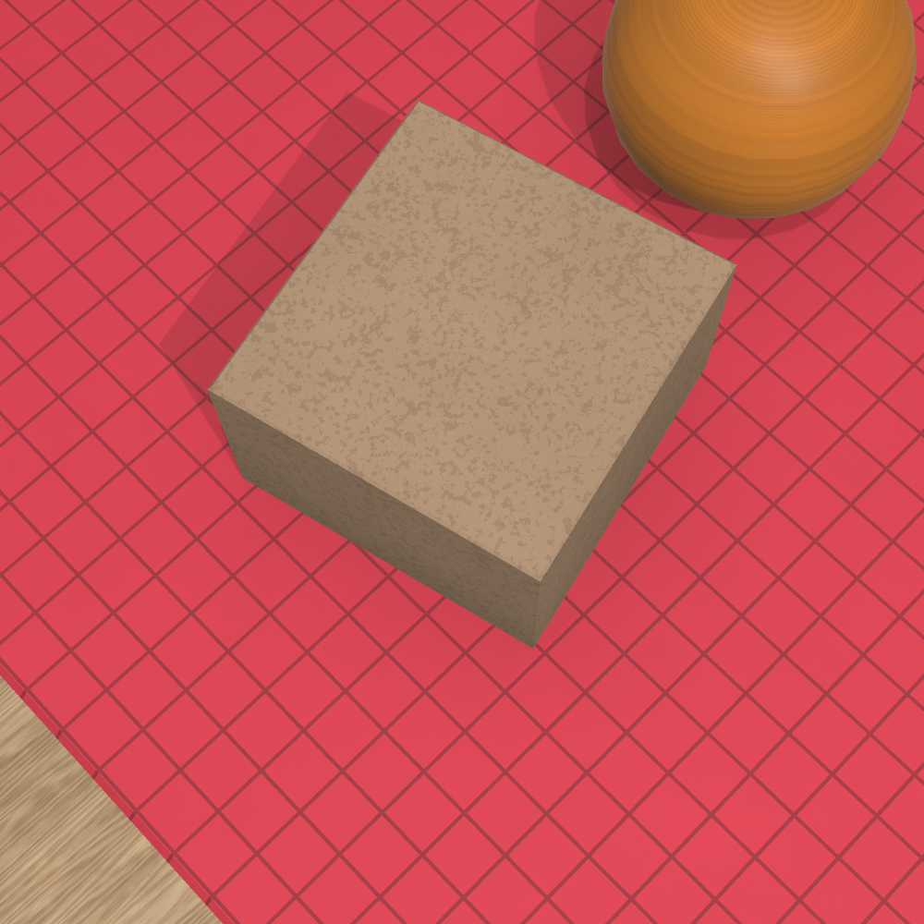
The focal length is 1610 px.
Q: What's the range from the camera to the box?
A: around 37.4 cm
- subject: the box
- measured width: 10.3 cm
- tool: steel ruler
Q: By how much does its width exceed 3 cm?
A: 7.3 cm
